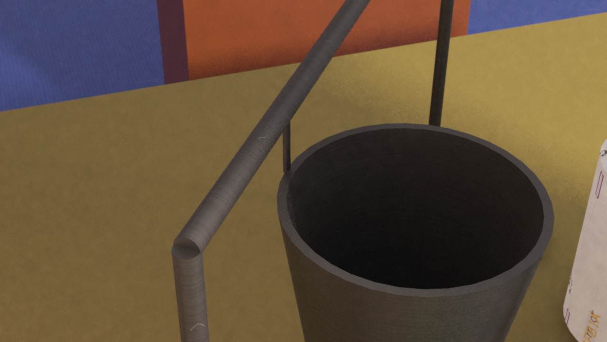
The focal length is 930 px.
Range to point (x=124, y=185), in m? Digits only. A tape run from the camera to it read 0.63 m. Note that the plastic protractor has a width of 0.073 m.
0.63
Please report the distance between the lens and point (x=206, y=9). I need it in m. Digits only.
1.353
